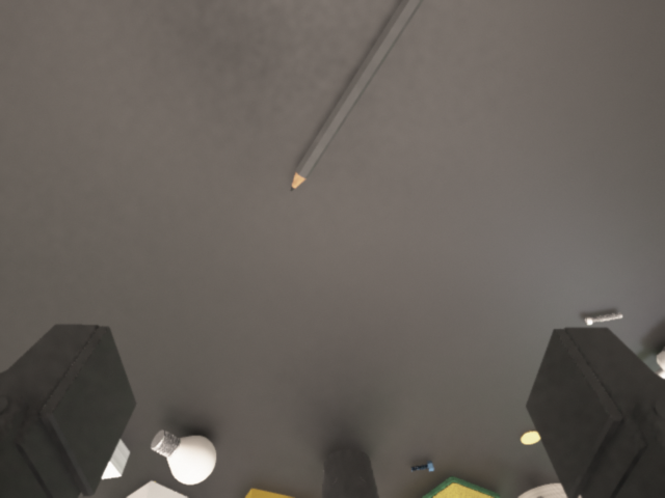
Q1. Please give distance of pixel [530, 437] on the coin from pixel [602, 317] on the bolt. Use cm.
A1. 15.2 cm.

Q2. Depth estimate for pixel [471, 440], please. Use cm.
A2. 41.2 cm.

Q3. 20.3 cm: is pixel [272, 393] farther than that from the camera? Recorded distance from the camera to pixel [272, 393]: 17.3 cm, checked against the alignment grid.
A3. Nope.

